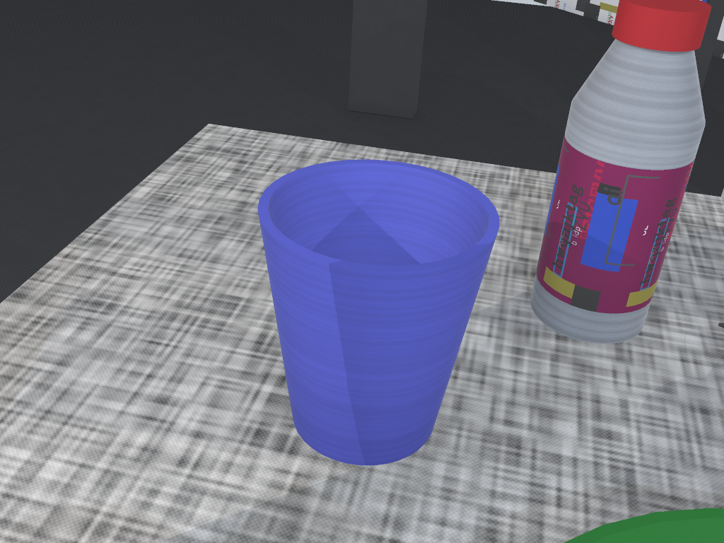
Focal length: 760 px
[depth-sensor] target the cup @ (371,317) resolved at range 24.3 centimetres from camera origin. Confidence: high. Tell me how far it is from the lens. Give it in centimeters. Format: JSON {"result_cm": 24.3}
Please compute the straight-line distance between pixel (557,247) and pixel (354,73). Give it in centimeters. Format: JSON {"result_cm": 278.7}
